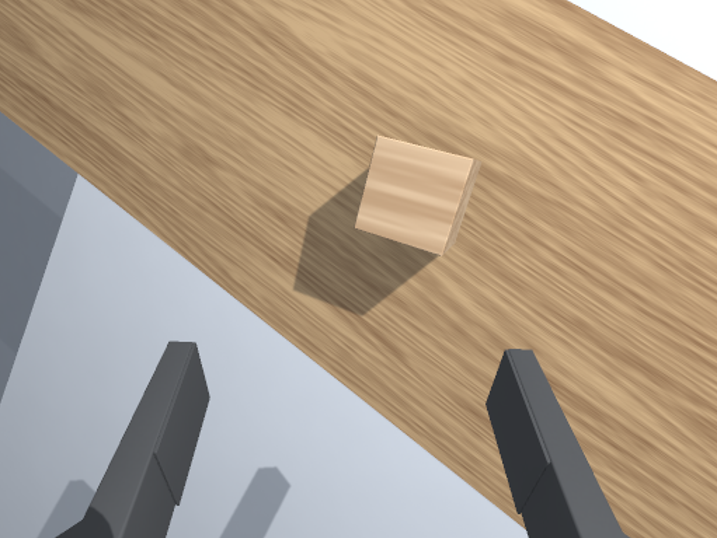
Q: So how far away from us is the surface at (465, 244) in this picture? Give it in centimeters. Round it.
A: Around 22 cm
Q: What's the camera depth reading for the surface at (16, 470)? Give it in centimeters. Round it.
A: Around 38 cm
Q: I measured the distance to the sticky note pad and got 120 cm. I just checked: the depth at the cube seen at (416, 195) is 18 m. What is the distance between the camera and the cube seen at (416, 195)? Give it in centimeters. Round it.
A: That 18 m doesn't fit this picture. I'd estimate 18 cm.
